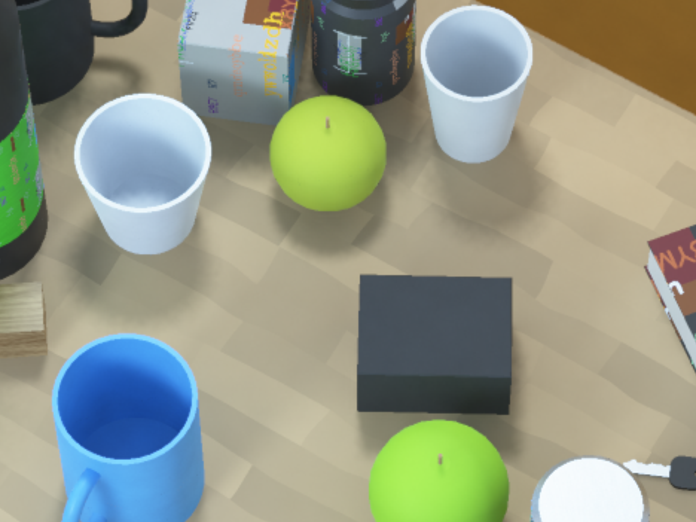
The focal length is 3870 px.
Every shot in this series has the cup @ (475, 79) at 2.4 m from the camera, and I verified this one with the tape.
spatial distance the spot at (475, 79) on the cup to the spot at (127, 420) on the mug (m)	0.3
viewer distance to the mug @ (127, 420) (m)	2.3
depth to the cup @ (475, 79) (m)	2.4
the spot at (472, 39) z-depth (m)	2.4
